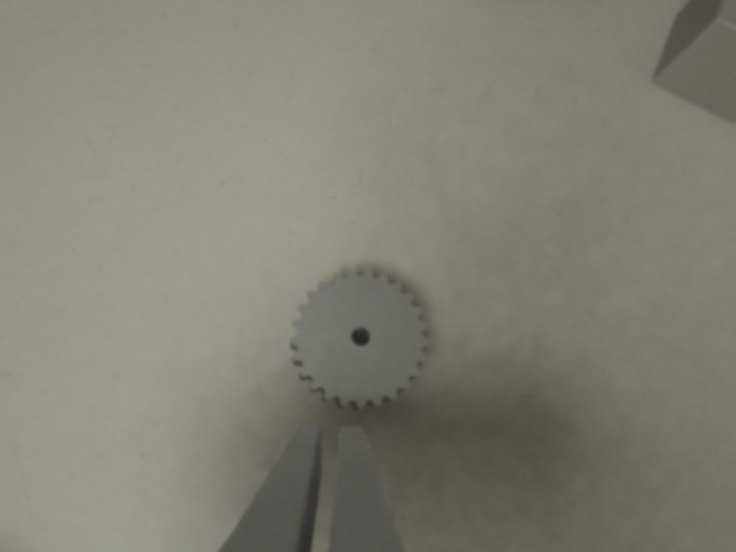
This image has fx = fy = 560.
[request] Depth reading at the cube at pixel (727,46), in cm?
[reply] 23 cm.
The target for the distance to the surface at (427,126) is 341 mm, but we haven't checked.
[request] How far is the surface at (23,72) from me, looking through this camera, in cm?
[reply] 22.5 cm.
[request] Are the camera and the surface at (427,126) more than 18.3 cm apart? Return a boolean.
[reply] True
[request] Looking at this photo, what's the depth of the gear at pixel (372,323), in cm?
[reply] 19.9 cm.
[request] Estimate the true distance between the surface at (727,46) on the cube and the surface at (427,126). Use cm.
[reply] 12.5 cm.
